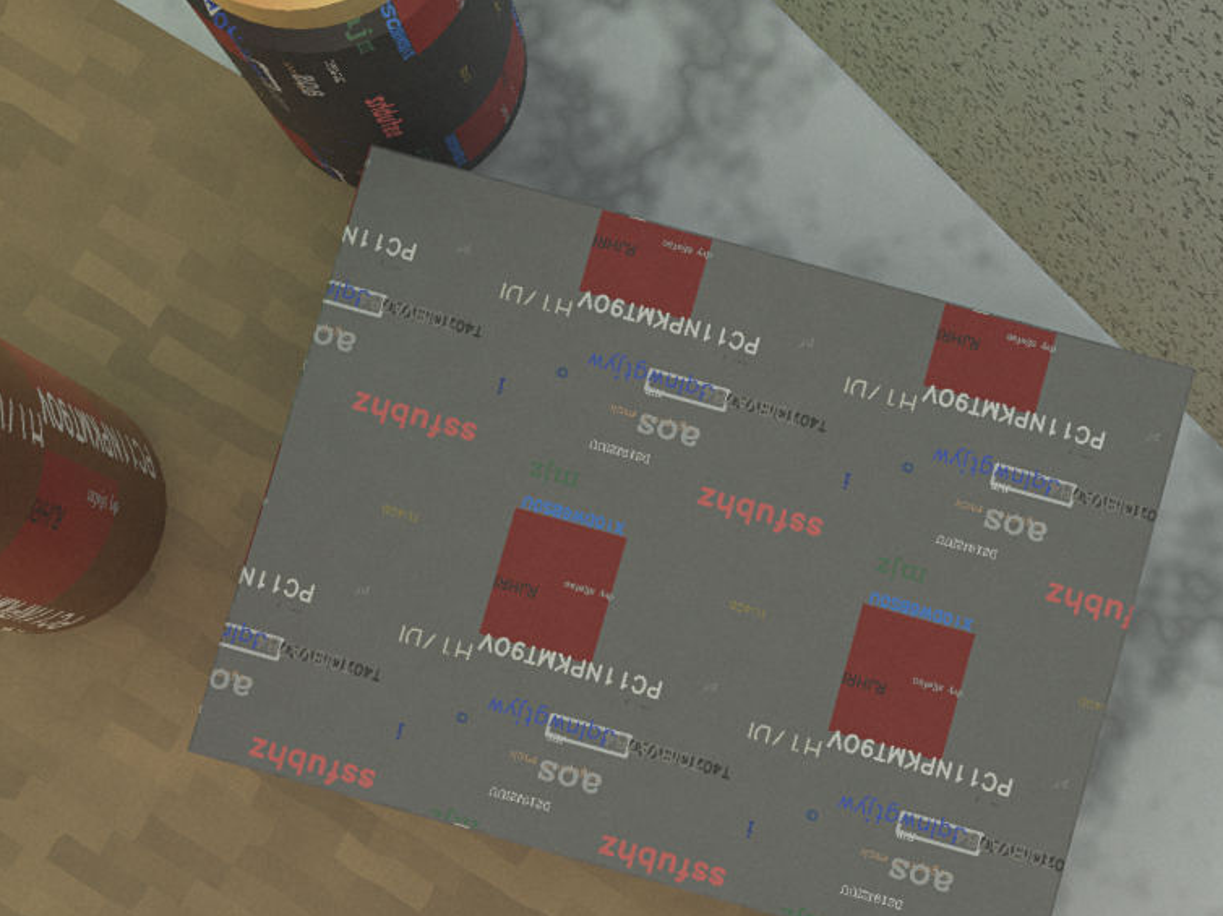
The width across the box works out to 0.212m.
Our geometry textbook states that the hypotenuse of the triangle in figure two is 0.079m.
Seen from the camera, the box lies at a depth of 0.504m.
